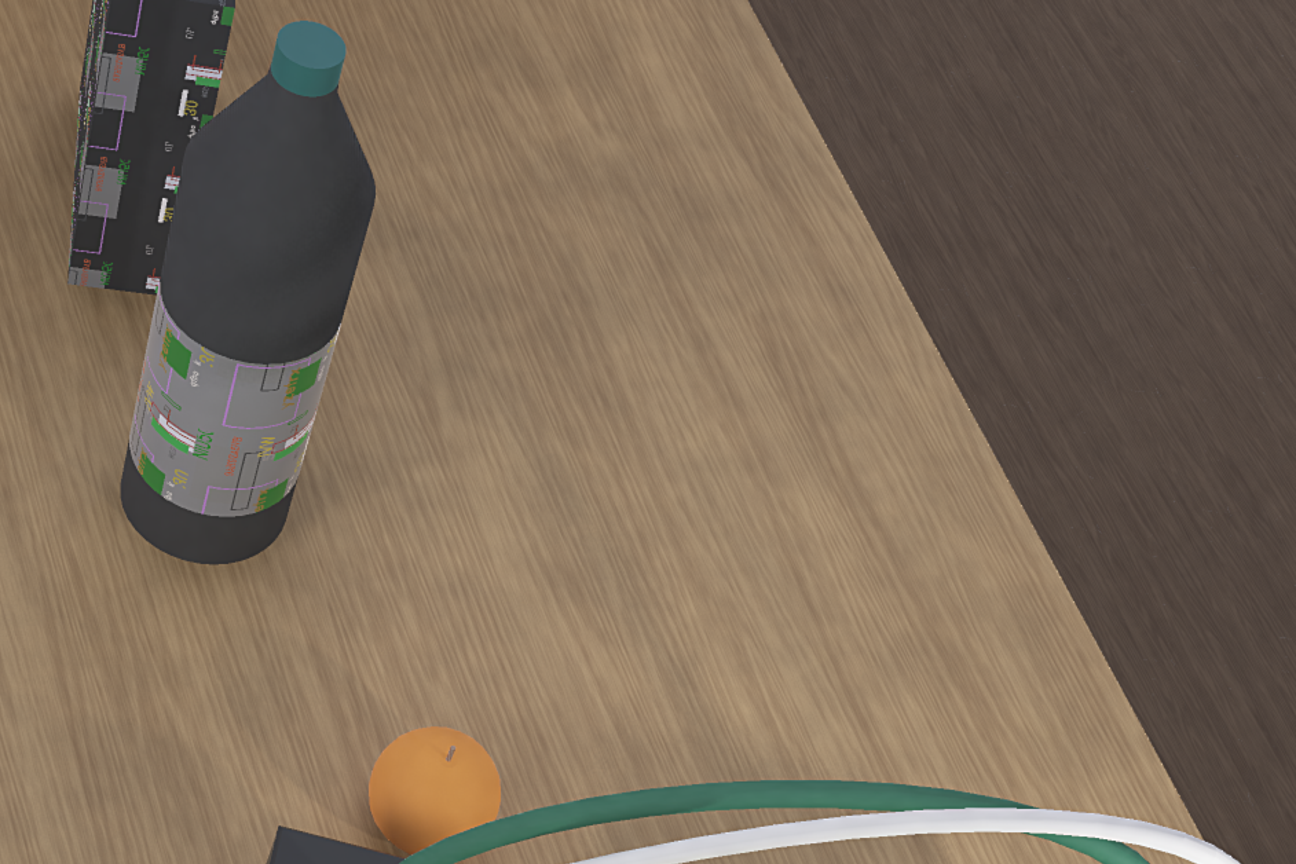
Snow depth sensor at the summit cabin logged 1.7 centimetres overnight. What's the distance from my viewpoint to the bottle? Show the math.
Actual span: about 8.6 cm
Opposite edges: (161, 273), (345, 310)
Apparent span = sqrt((345 - 161)^2 + (310 - 273)^2) = 188 px
Focal length: about 2510 px
Depth = focal length * actual span / apparent span = 2510 * 8.6 / 188 = 114.8 cm
